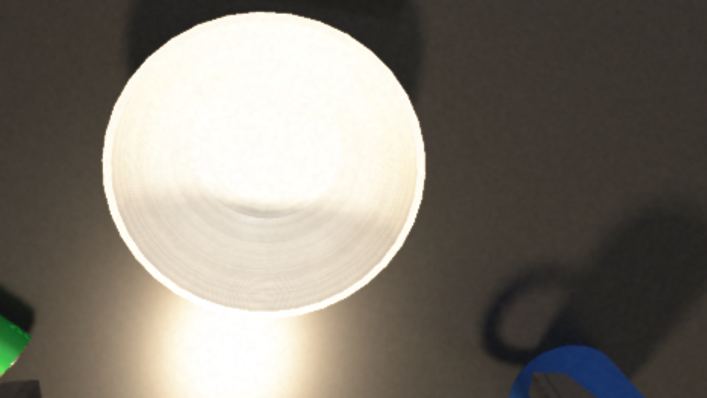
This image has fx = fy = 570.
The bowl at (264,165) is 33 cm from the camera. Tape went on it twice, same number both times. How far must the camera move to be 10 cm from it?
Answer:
23 cm
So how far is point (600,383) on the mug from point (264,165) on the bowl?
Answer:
Roughly 25.5 cm
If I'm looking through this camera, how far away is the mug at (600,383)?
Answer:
Roughly 37.6 cm
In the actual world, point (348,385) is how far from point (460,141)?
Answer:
Roughly 18.7 cm
